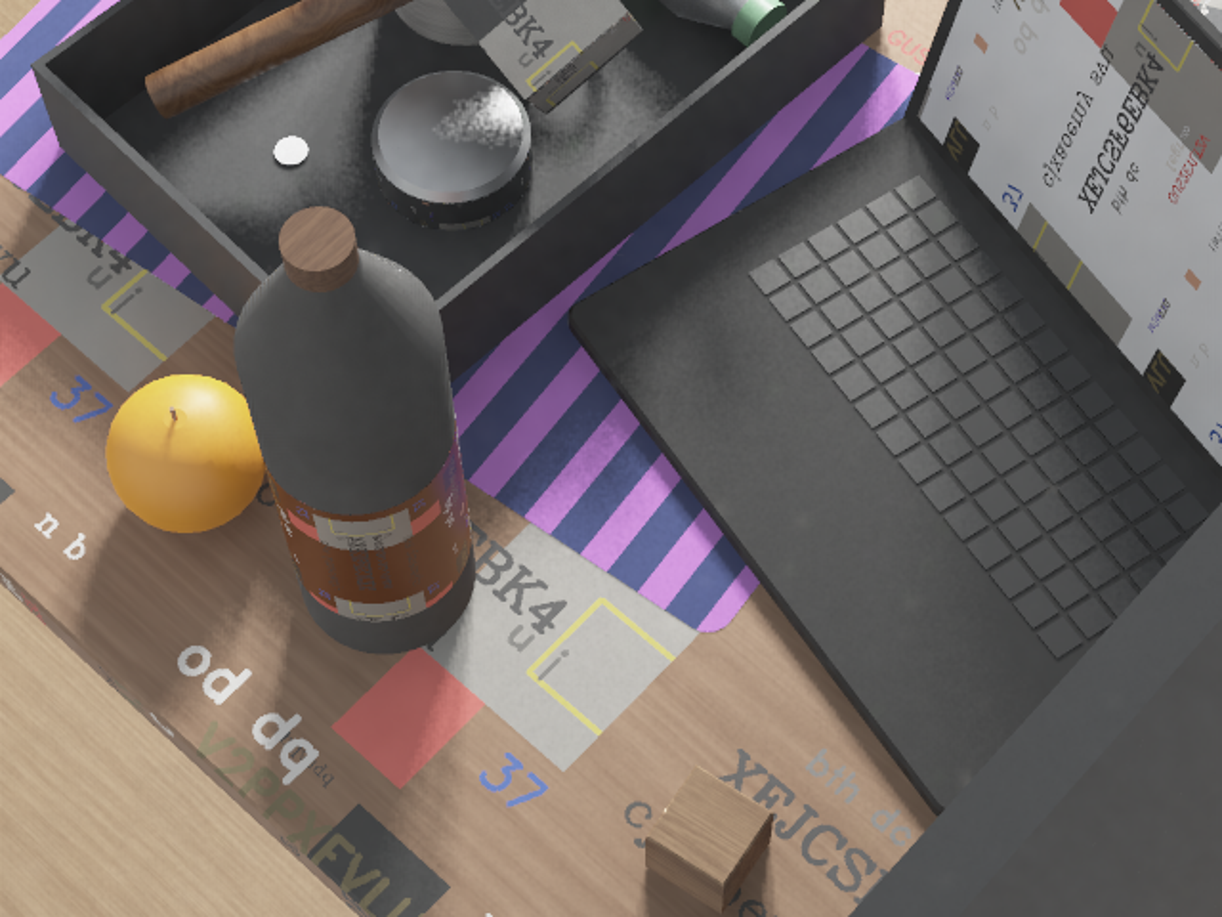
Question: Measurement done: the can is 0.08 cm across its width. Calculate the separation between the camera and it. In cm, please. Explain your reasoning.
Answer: 0.08 cm can't be right, so I'll go by the picture.
Physical size ≈ 8.4 cm
Edges: (373, 150), (531, 150)
Apparent size = 531 − 373 = 158 px
Focal length ≈ 2560 px
Depth = focal length × physical size / apparent size = 2560 × 8.4 / 158 = 136.1 cm
